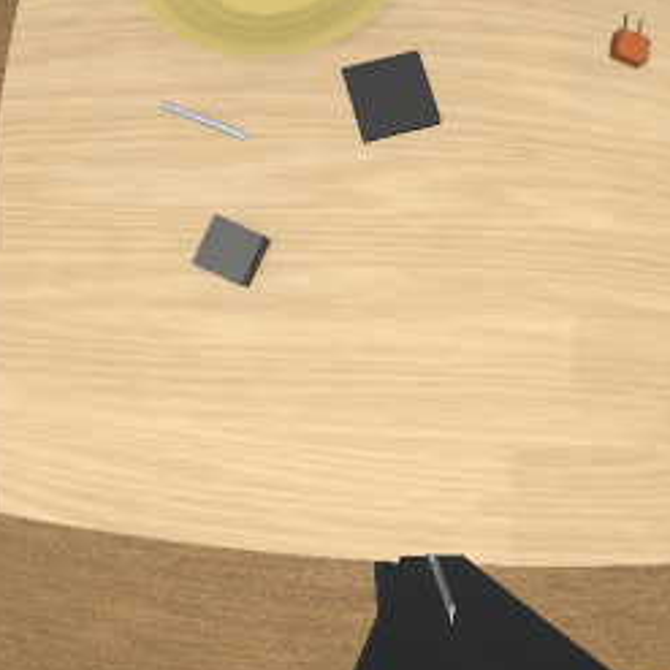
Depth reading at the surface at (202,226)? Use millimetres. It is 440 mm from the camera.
It's 440 mm, as stated.
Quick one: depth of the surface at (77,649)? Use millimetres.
Depth: 1404 mm.
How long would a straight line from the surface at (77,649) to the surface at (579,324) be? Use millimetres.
1549 mm
